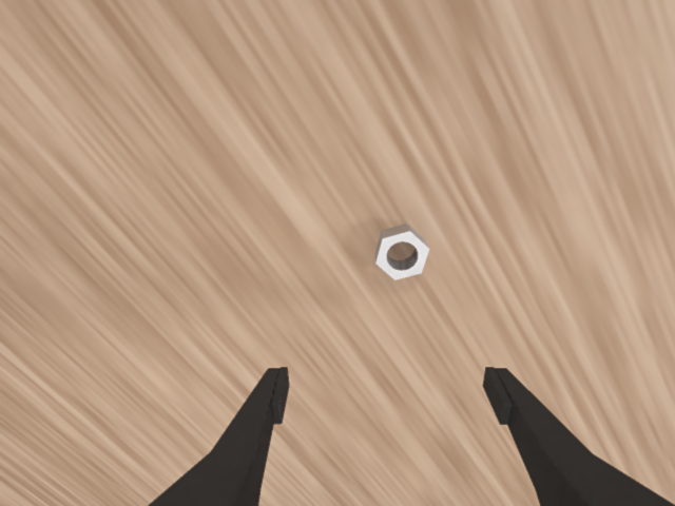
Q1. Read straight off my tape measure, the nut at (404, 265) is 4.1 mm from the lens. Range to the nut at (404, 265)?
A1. About 134 mm, going by the photo. Is 4.1 mm a typo?

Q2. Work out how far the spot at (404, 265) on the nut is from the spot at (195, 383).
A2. 106 mm

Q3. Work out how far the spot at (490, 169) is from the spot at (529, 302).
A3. 54 mm

